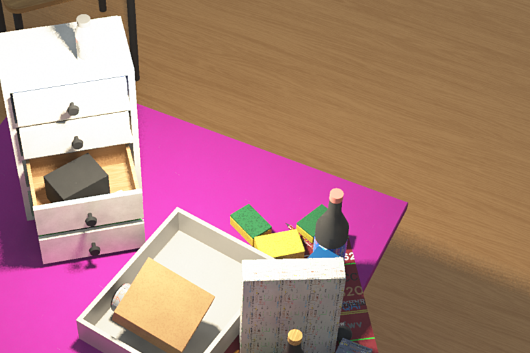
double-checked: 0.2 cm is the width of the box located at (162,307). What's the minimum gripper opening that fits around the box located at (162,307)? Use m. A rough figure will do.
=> About 0.2 meters, going by the photo. Is 0.2 cm a typo?
